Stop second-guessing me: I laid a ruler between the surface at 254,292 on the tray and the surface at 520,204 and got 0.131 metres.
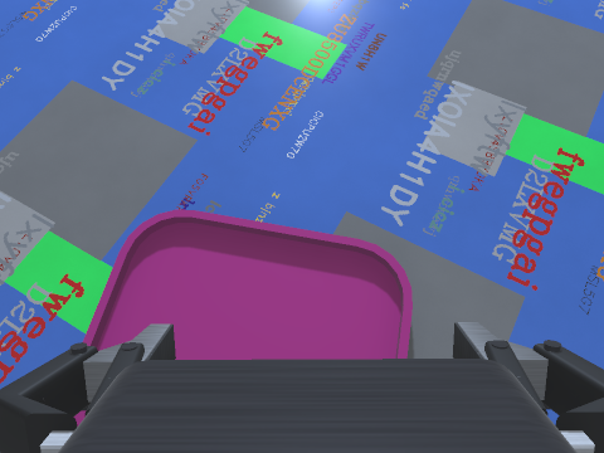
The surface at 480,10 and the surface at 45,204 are 0.264 metres apart.
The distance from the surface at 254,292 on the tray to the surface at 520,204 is 0.131 metres.
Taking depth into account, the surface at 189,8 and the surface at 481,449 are 0.297 metres apart.
